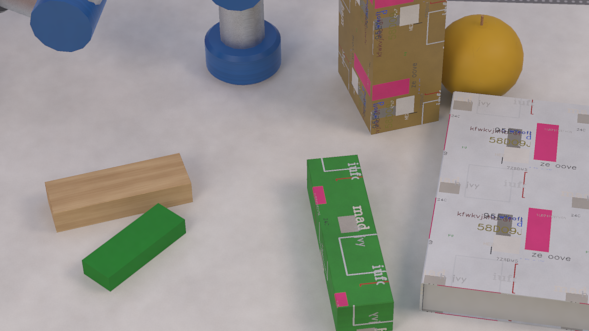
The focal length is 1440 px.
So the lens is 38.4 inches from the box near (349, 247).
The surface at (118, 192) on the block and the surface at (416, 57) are 9.5 inches apart.
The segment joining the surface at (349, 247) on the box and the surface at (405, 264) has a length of 2 inches.
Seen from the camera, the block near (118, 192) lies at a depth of 40.7 inches.
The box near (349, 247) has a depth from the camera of 38.4 inches.
